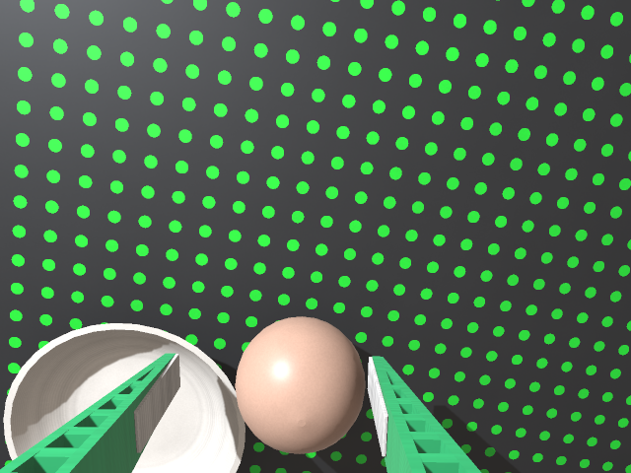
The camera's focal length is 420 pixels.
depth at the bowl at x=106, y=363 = 21 centimeters.
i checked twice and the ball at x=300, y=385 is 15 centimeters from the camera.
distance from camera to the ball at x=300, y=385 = 15 centimeters.
